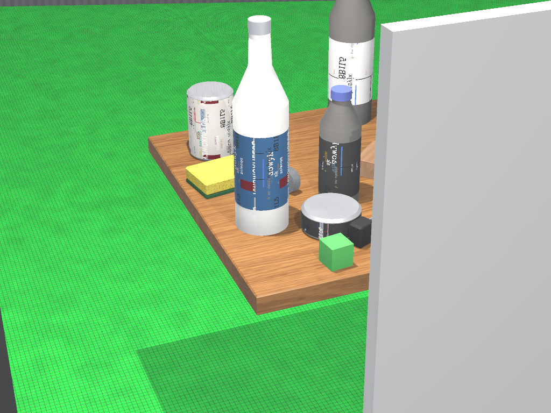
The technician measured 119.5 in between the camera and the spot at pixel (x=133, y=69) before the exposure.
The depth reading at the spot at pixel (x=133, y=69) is 119.5 in.
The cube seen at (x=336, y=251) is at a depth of 43.1 in.
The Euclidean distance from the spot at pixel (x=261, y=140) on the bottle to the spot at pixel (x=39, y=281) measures 40.7 in.
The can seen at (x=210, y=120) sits 51.7 in from the camera.
